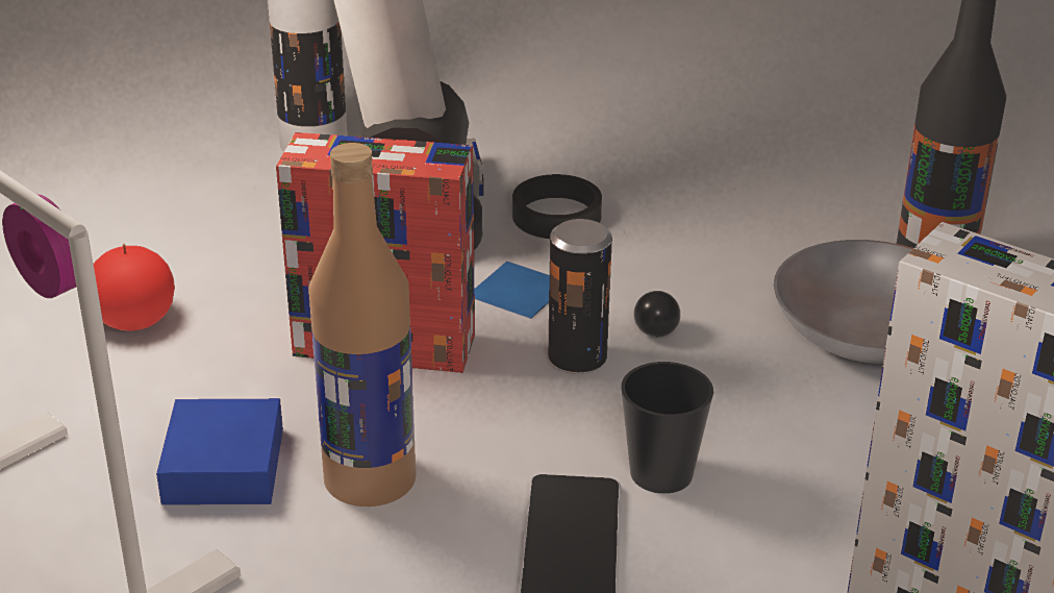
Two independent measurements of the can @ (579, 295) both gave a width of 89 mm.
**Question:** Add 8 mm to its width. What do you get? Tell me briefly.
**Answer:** It works out to 97 mm.

